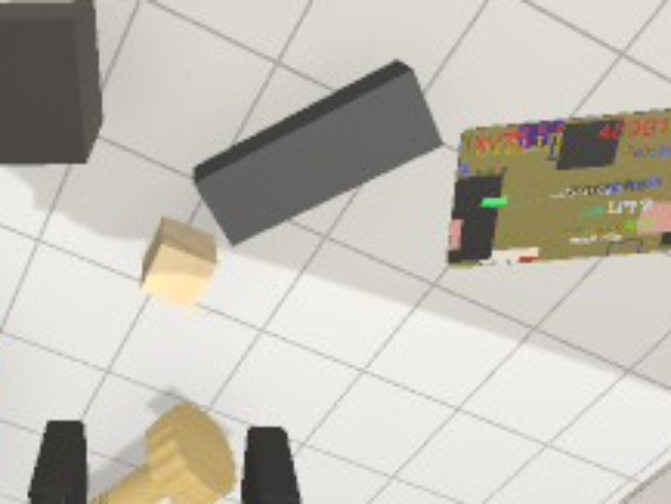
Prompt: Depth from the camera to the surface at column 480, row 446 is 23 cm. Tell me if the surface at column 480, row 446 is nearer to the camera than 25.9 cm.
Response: yes

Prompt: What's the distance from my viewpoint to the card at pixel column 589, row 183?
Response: 18.1 cm

